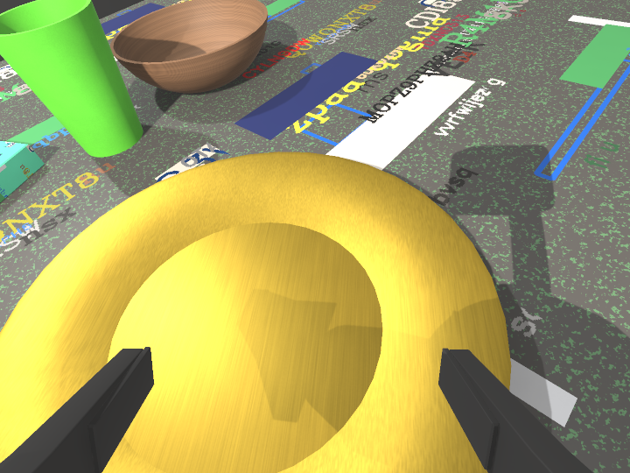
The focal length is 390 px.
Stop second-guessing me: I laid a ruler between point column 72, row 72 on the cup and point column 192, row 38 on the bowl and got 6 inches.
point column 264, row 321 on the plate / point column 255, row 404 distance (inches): 1.3
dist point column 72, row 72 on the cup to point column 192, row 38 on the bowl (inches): 6
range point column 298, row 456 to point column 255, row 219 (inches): 4.4
